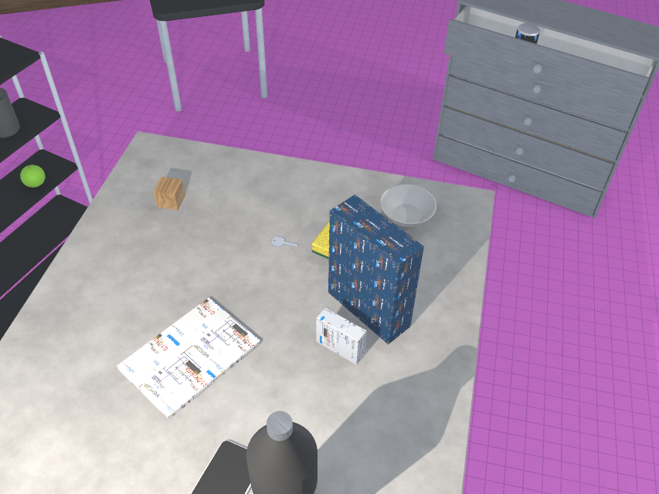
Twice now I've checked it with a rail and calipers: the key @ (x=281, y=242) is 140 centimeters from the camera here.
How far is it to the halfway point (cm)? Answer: Going by the figure you gave, it's 70 centimeters.
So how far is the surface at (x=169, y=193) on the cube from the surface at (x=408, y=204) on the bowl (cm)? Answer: Straight line: 49 centimeters.
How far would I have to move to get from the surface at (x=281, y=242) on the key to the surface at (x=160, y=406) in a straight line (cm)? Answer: It comes to 40.8 centimeters.
